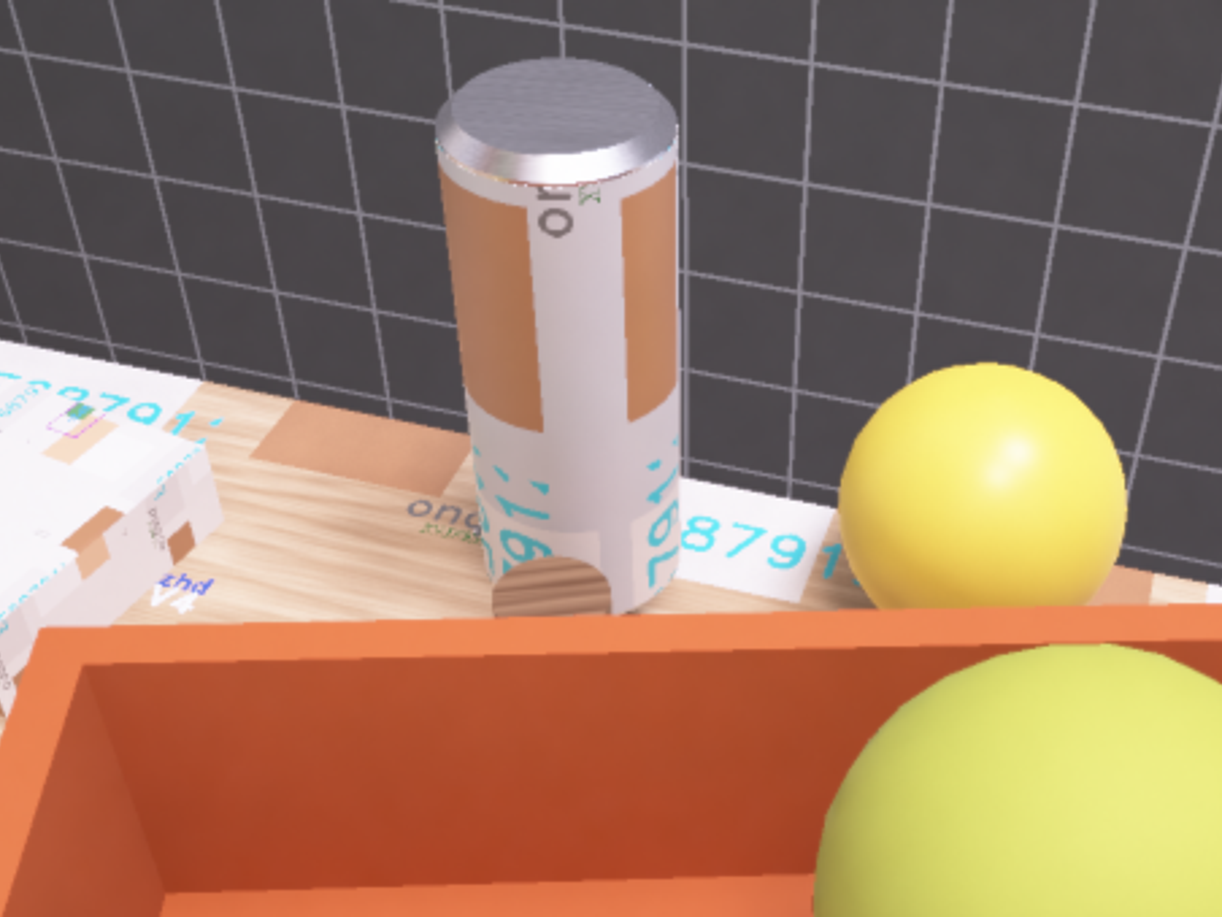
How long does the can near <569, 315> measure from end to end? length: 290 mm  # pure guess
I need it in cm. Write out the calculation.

Distance from the camera ≈ 39.8 cm
Endpoints: (556, 58), (560, 555)
Apparent size = √((560 - 556)² + (555 - 58)²) = 497 px
Focal length ≈ 1680 px
Real size = distance from the camera × apparent size / focal length = 39.8 × 497 / 1680 = 11.8 cm
